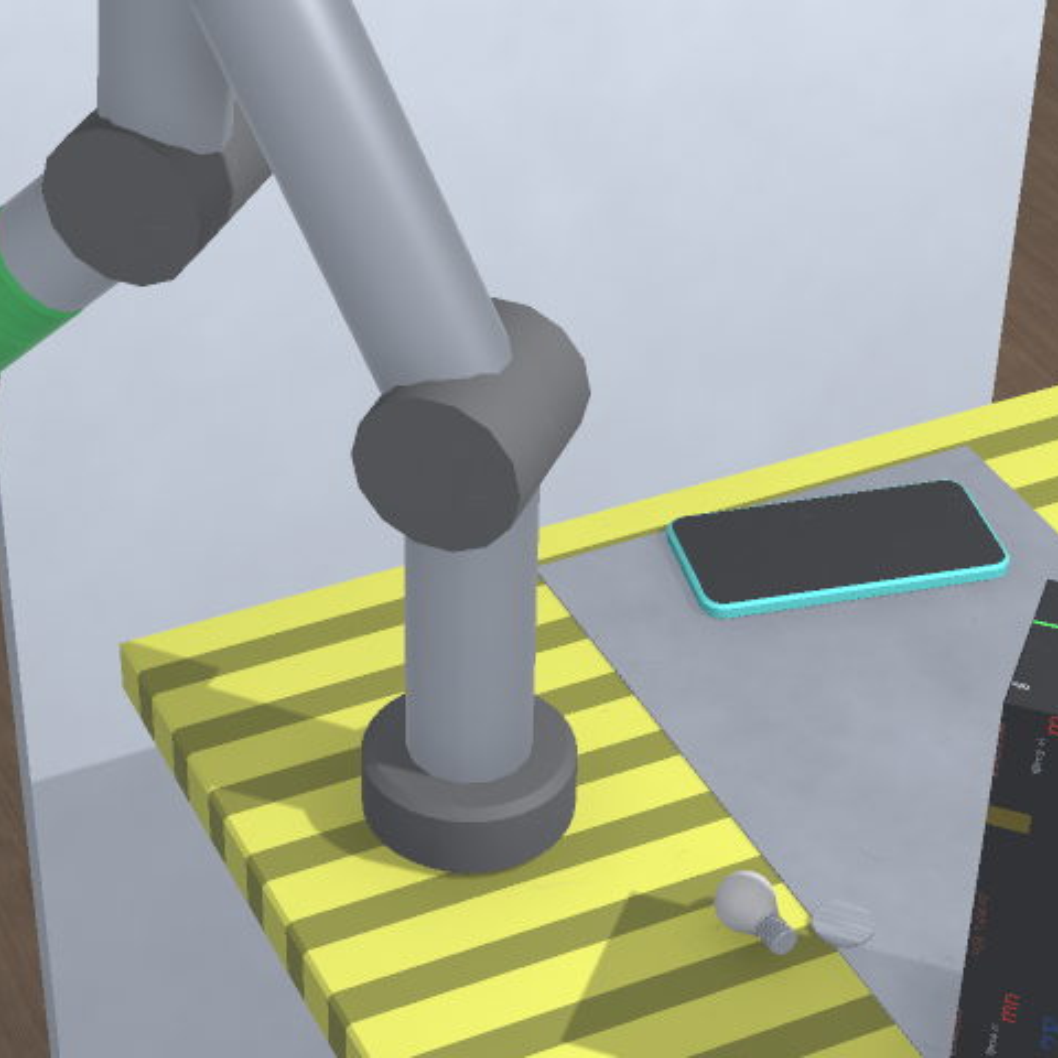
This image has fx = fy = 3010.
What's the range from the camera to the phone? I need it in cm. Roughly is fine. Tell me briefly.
135 centimetres from the camera.
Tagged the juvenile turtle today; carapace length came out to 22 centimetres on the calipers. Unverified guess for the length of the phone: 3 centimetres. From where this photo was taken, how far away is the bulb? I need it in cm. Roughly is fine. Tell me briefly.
Estimated at 115 centimetres.
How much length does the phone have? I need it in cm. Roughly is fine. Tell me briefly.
About 14 centimetres, I think.
